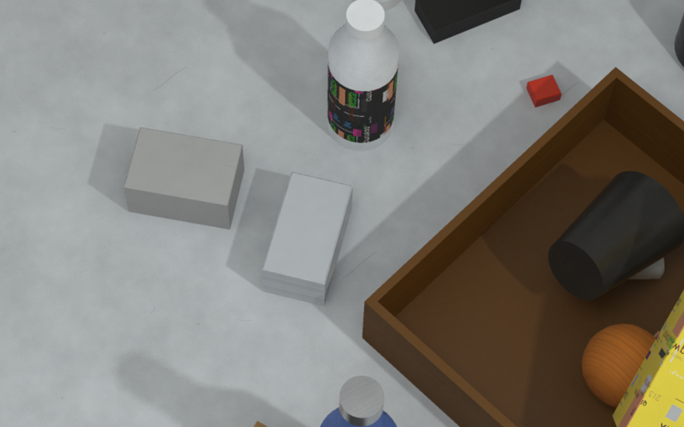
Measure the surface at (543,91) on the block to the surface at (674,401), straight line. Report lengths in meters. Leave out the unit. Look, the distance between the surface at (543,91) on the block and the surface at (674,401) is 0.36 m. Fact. 0.36
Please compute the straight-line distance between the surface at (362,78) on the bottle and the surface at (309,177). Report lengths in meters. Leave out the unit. 0.1
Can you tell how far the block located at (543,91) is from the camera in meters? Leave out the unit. 1.56
